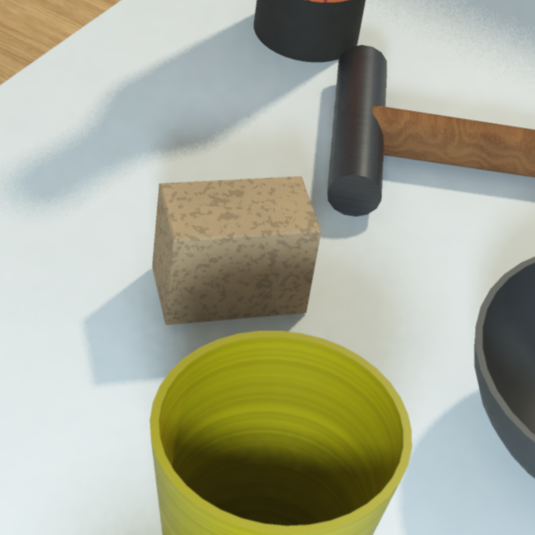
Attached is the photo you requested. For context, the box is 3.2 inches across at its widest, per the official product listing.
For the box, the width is 3.2 inches.
